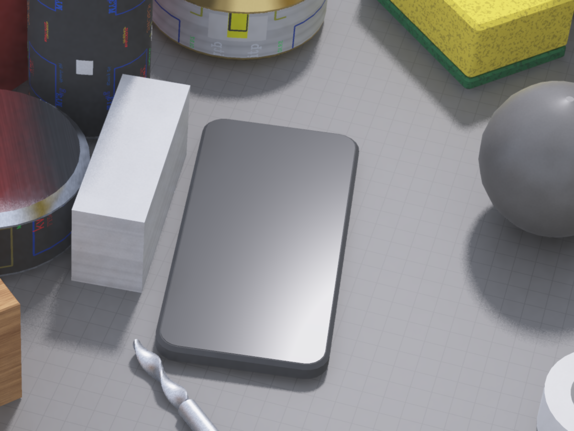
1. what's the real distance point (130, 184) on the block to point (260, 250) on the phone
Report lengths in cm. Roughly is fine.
~6 centimeters.
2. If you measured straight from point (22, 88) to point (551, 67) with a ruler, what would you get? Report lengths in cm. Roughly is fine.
~24 centimeters.
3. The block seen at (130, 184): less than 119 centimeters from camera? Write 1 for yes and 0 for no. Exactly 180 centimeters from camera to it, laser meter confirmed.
0
